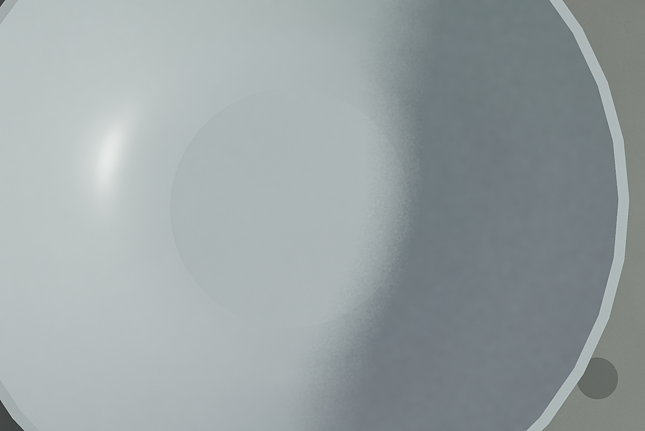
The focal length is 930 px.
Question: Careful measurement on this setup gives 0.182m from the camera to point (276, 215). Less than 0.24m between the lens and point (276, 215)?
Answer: Yes.

